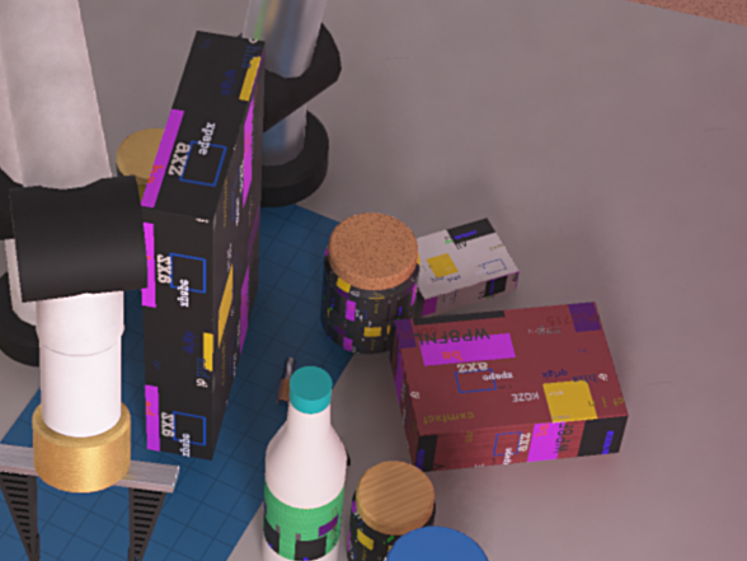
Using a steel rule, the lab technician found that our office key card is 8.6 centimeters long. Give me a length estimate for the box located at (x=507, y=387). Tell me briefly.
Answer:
The true length of the box located at (x=507, y=387), not its pixel size, is 18 centimeters.
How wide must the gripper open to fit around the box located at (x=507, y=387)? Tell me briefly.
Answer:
The span of the box located at (x=507, y=387) from edge to edge is 13 centimeters.
